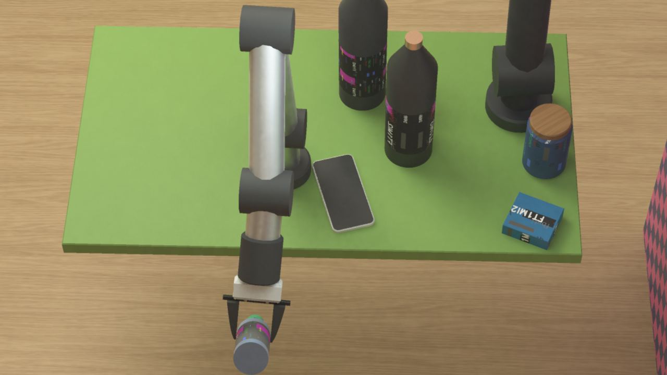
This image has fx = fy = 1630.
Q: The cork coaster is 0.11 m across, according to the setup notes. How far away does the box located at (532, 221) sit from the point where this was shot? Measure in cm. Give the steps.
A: Actual span ≈ 8.8 cm
Endpoints: (509, 212), (556, 229)
Apparent span = √((556 - 509)² + (229 - 212)²) = 50 px
Depth = focal length × actual span / apparent span = 1630 × 8.8 / 50 = 286.9 cm
